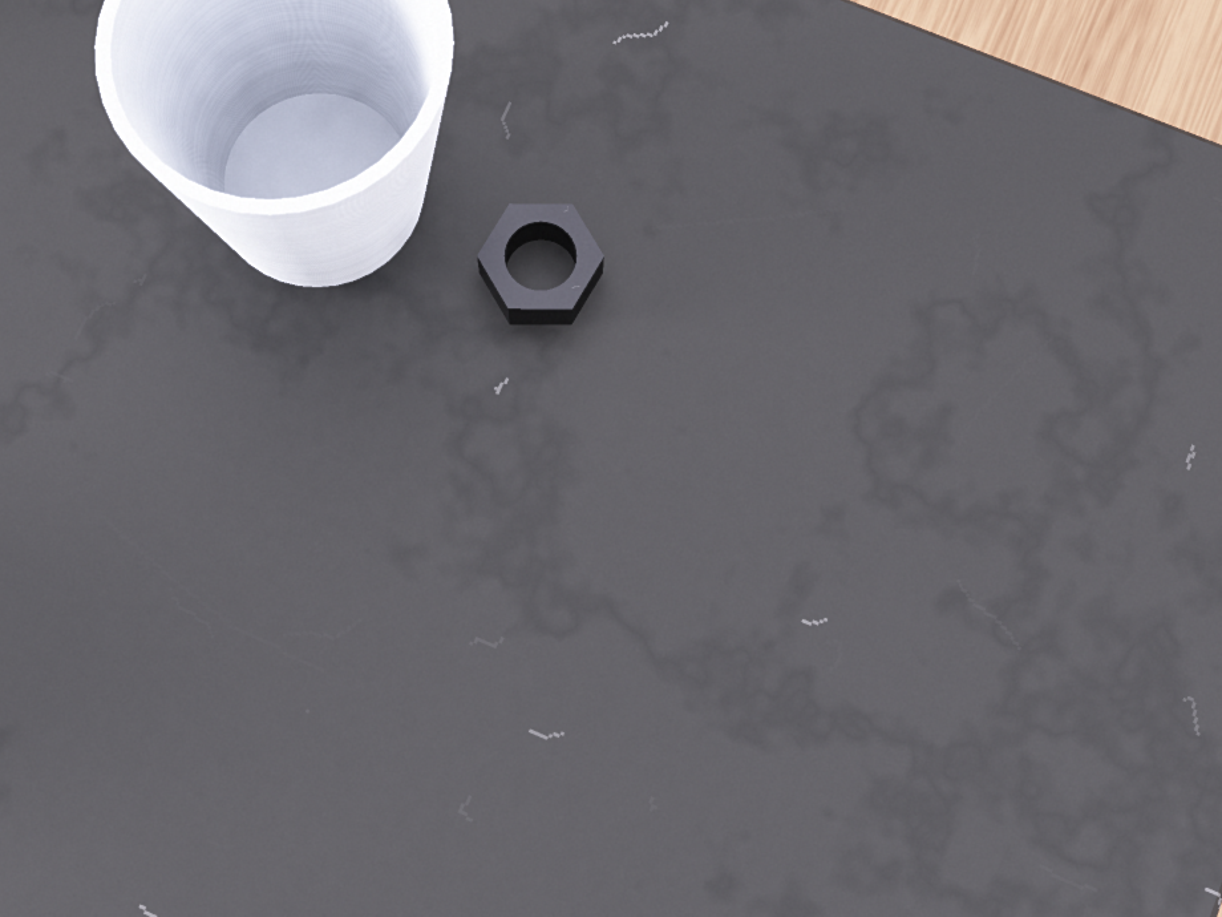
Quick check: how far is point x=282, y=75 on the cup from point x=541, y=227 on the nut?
72 mm
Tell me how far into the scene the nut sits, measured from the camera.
494 mm
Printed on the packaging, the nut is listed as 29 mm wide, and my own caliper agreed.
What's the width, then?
29 mm
